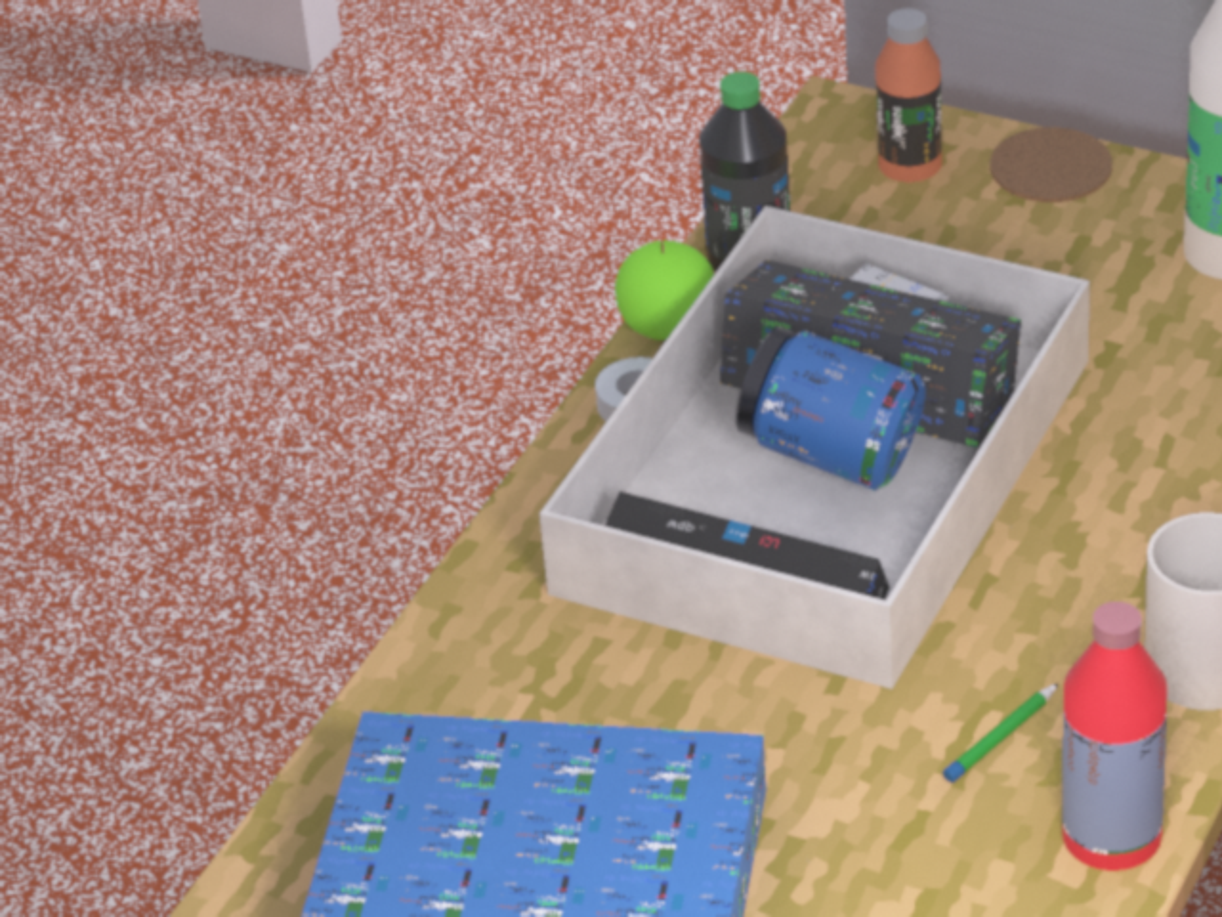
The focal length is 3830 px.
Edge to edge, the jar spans 0.3 ft.
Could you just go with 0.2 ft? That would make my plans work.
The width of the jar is 0.3 ft.
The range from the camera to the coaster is 10 ft.
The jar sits 8.7 ft from the camera.
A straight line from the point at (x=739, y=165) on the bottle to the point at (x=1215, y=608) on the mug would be 1.9 ft long.
